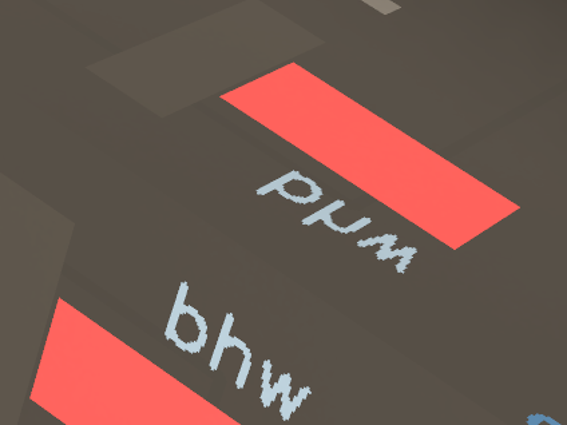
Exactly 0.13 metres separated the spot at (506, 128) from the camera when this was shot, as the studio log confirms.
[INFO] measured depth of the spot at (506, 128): 0.13 metres
